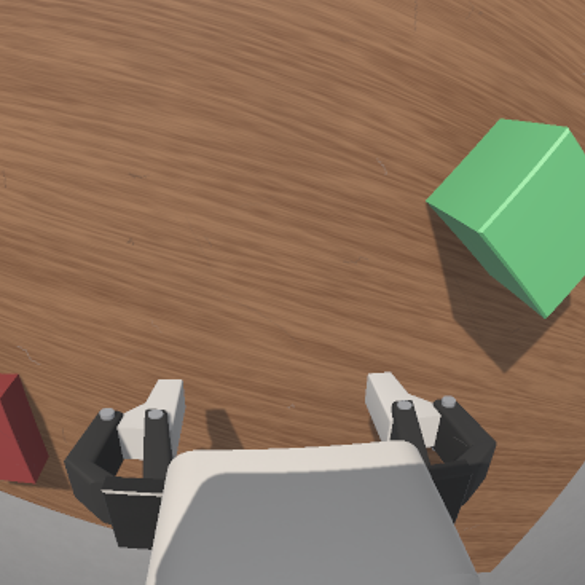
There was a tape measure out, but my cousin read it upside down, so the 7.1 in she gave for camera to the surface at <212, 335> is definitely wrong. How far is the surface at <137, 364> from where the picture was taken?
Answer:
7.3 in
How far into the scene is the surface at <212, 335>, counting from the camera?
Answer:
7.2 in
